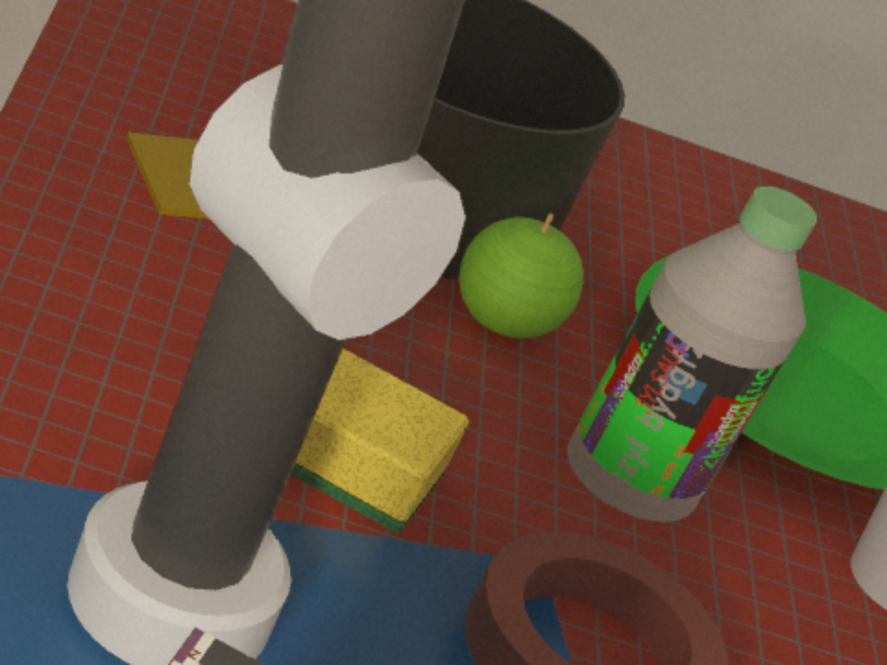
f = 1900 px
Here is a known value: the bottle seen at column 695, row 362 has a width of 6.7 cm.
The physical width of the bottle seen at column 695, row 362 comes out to 6.7 cm.
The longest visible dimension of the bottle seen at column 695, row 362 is 16.3 cm.
